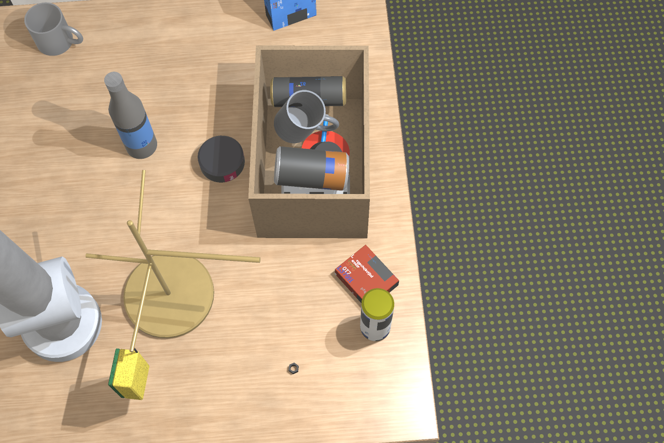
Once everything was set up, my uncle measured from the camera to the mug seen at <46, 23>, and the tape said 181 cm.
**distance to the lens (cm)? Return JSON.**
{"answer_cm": 181}

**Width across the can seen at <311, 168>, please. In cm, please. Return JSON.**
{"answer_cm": 6}

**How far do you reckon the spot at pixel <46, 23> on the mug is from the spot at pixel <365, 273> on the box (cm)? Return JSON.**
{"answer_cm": 83}

